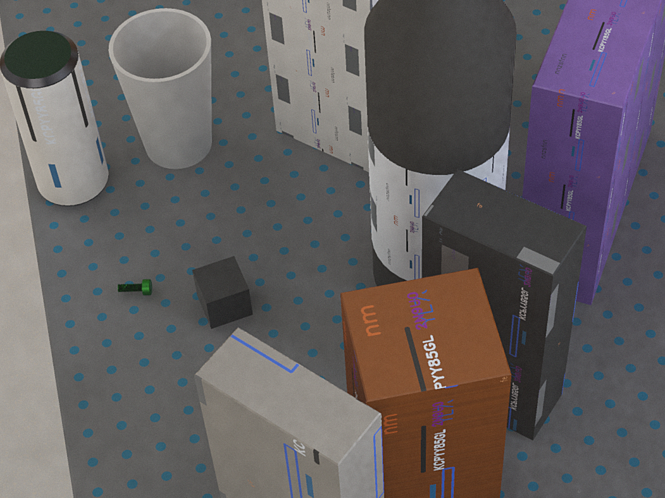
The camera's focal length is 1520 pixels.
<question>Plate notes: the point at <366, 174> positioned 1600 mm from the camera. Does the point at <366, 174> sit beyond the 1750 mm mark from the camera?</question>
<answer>Nope.</answer>
